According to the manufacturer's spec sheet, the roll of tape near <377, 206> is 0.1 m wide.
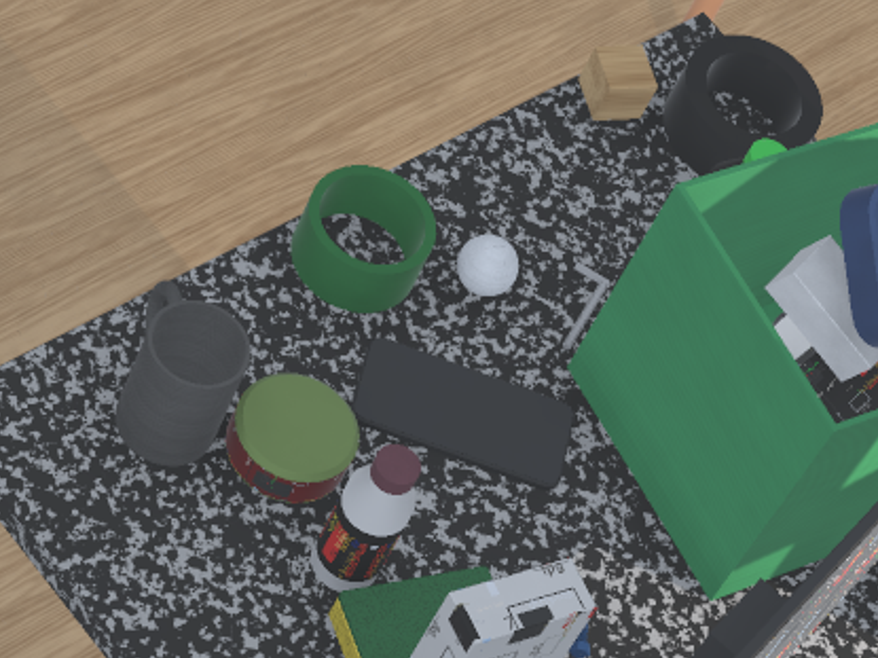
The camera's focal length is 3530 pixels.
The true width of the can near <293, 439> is 0.1 m.
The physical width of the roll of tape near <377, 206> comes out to 0.1 m.
